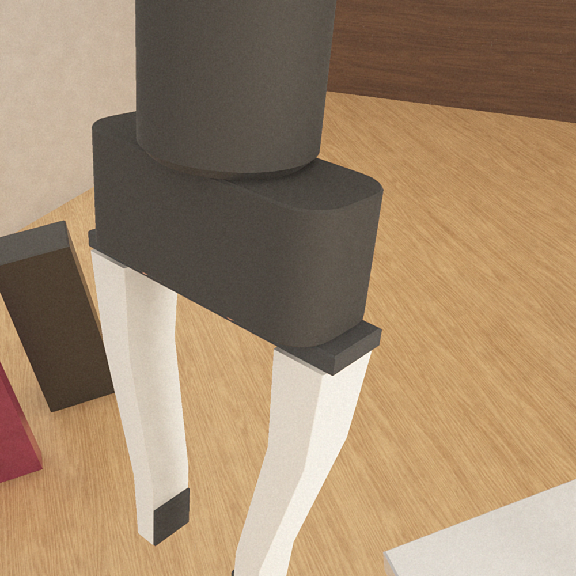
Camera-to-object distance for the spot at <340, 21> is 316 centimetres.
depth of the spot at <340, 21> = 316 centimetres
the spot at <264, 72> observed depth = 17 centimetres
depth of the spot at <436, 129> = 290 centimetres
